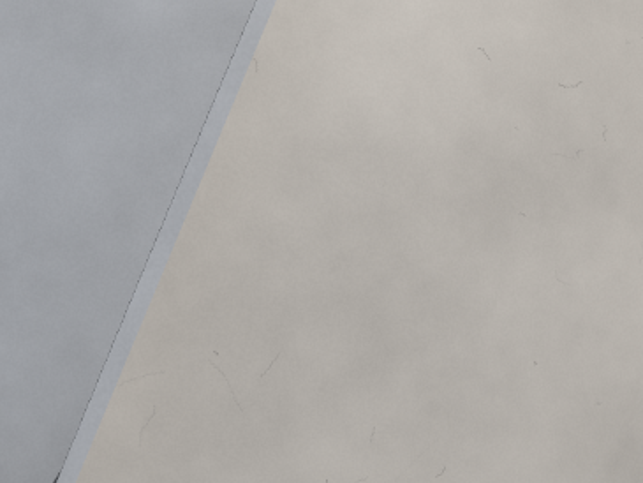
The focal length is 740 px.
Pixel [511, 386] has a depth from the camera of 23.1 cm.
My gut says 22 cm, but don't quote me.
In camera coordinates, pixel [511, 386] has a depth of 23.1 cm.
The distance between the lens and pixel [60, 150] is 19.7 cm.
